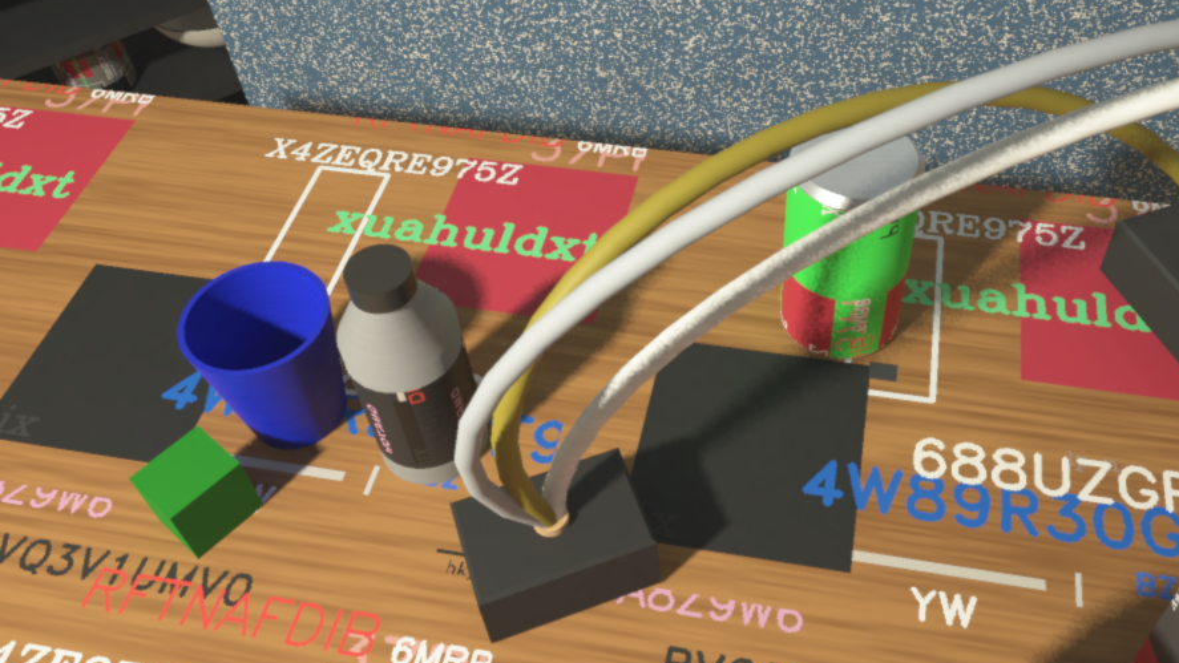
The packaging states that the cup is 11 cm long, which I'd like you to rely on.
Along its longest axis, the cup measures 11 cm.
